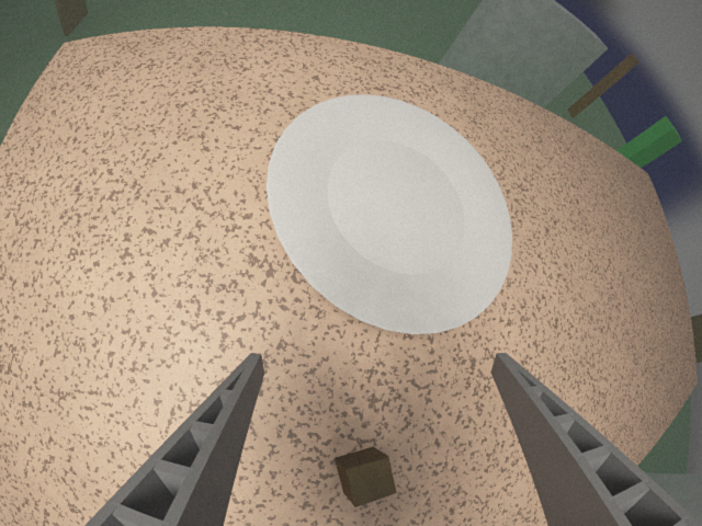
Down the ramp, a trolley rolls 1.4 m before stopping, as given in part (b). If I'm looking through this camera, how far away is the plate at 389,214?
It's about 0.275 m away.
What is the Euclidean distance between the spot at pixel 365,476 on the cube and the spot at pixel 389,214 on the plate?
My estimate is 0.211 m.
